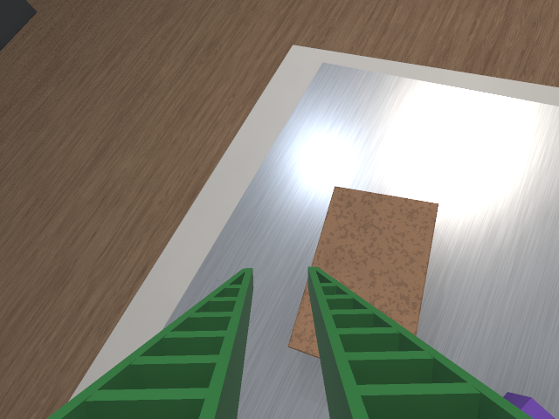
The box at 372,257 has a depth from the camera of 23 cm.
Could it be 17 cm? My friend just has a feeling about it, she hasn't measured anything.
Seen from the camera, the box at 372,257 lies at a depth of 23 cm.
